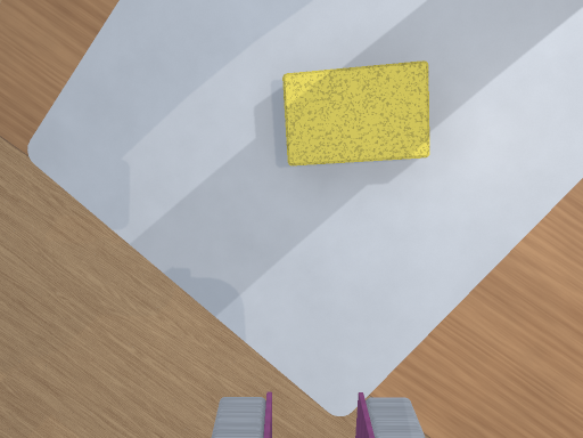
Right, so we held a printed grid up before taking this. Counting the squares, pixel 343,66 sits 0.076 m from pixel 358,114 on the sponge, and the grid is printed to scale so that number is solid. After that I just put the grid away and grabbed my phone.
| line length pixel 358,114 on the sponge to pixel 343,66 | 0.076 m |
